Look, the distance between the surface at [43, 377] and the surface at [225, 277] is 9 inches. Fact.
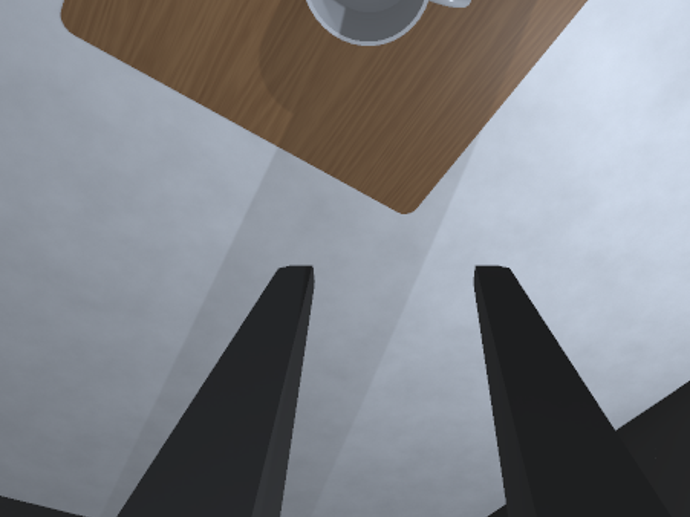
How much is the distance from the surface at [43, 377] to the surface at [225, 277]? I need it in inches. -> 9
